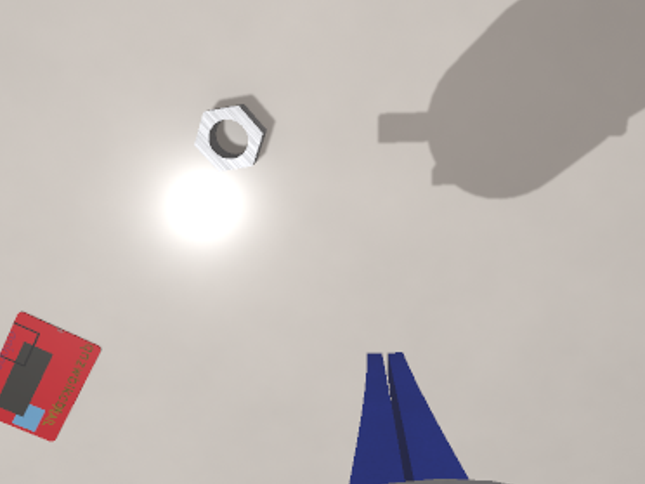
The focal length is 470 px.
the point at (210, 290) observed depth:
29.8 cm
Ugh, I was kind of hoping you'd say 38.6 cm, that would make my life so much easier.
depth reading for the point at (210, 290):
29.8 cm
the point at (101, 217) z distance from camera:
28.4 cm
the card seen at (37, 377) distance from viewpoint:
32.1 cm
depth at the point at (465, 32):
24.4 cm
